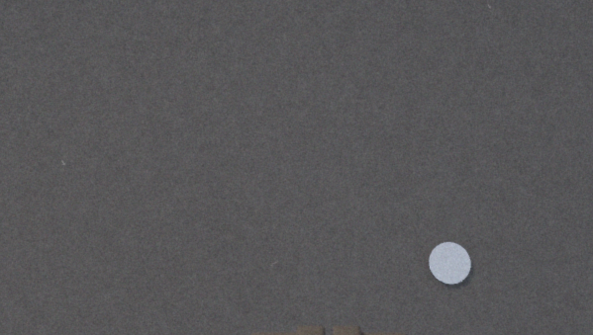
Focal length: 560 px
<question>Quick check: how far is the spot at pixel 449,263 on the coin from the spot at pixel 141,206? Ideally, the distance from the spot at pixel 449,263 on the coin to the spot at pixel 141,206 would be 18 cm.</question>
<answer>14.9 cm.</answer>
